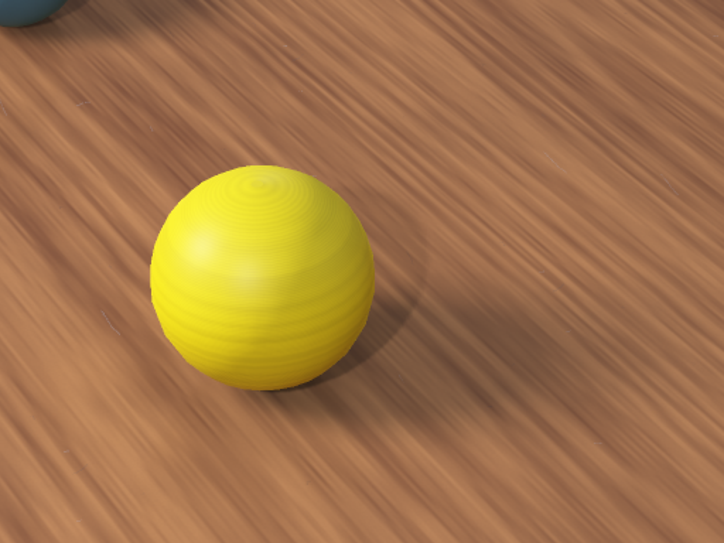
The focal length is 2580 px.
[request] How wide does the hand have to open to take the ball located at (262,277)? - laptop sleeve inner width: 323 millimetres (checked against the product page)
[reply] 65 millimetres
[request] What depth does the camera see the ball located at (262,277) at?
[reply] 732 millimetres
